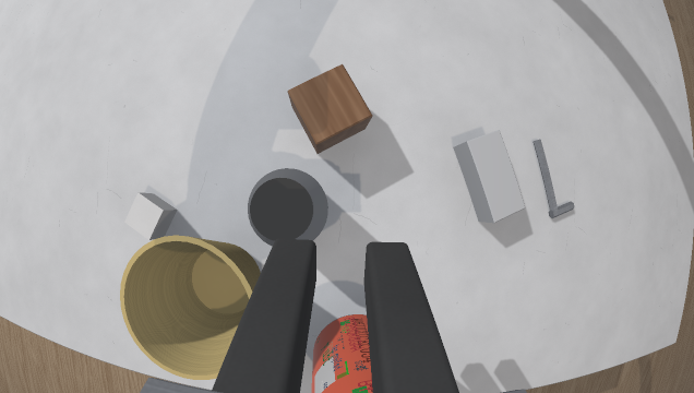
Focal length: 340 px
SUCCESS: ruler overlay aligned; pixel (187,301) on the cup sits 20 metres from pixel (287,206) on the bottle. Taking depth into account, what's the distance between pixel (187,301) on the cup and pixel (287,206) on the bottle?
That 20 metres doesn't fit this picture. I'd estimate 0.132 metres.
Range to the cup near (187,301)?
0.218 metres
